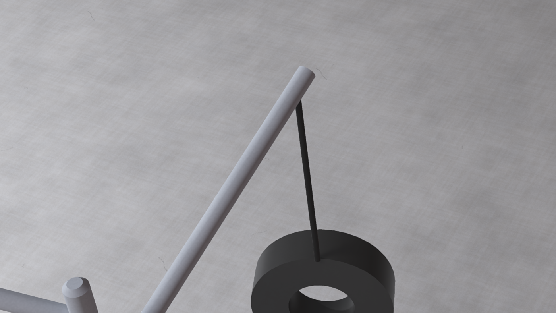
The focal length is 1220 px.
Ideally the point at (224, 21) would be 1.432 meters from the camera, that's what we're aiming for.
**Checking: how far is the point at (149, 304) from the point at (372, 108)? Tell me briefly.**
0.575 meters or so.

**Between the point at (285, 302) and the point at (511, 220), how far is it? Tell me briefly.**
Around 0.36 meters, point to point.

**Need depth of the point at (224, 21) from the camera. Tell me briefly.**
Roughly 1.136 meters.

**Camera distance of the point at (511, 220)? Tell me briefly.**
0.9 meters or so.

